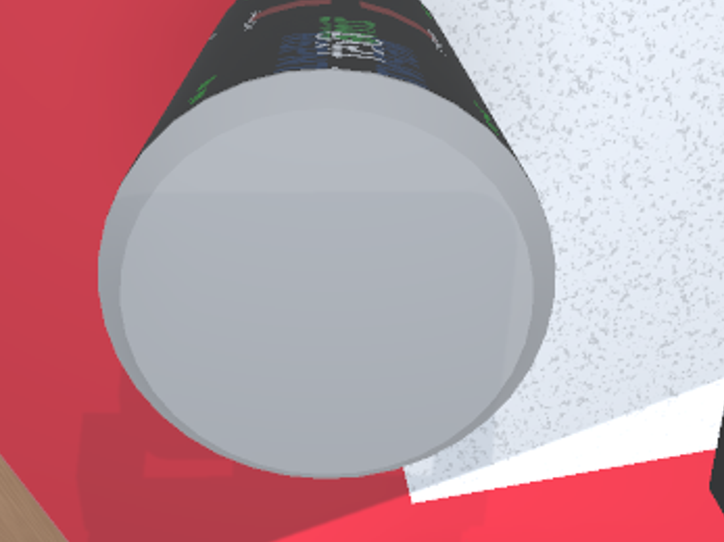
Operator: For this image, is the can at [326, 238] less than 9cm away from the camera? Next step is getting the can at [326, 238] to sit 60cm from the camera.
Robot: nope
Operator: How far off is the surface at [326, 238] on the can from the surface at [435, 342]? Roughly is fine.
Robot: around 2cm
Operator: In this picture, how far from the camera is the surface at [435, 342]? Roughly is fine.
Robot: around 13cm
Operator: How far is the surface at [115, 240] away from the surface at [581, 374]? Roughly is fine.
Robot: around 19cm
